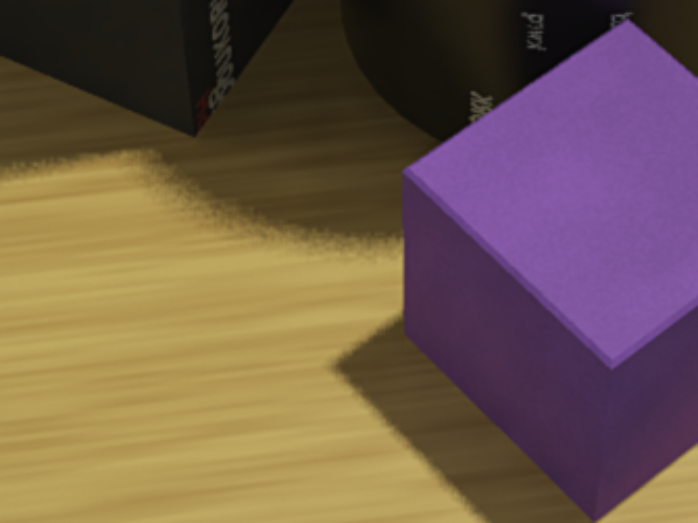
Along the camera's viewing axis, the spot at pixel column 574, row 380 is 36 centimetres out.
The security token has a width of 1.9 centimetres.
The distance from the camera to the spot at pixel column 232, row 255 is 42 centimetres.
